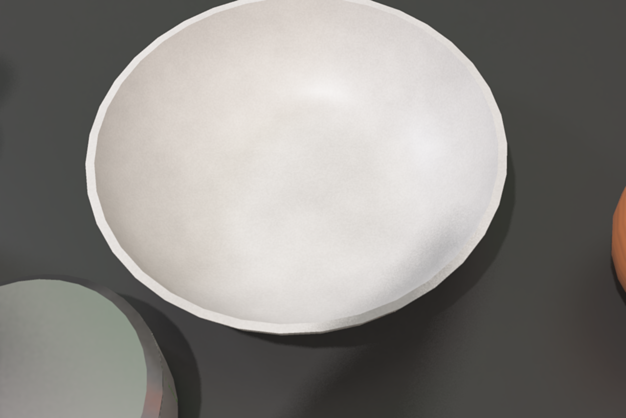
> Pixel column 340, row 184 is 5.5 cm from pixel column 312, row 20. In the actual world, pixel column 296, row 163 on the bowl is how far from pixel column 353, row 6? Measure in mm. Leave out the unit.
53
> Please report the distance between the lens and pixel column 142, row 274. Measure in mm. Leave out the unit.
207
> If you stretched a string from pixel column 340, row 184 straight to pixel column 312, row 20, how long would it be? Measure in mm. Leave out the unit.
55
